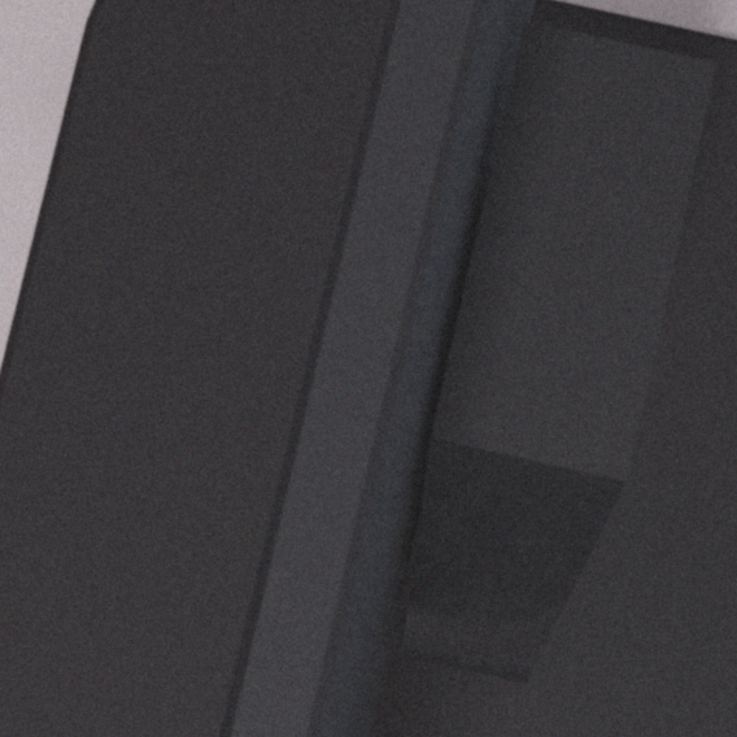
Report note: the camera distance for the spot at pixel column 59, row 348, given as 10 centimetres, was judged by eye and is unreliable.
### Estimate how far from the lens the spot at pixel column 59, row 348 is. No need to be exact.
about 74 centimetres

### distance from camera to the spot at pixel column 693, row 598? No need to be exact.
about 73 centimetres

